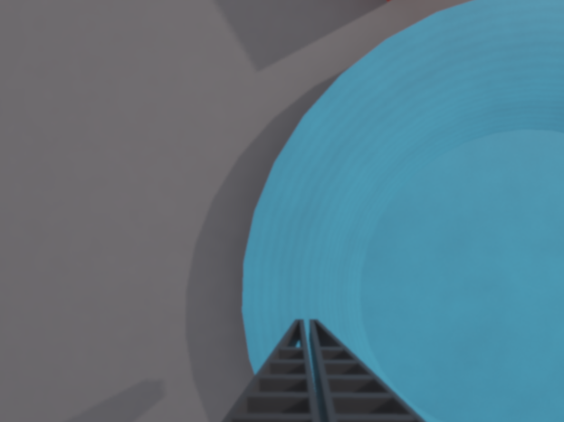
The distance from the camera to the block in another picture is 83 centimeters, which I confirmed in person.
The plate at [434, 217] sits 16.6 centimeters from the camera.
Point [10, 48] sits 16 centimeters from the camera.
